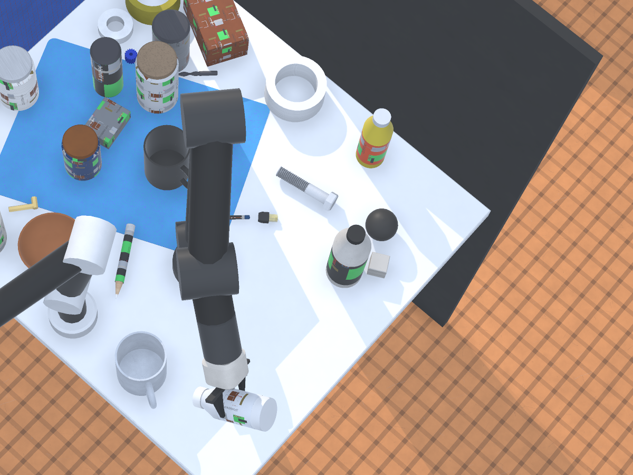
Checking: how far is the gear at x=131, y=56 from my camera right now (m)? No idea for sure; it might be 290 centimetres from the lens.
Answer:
2.64
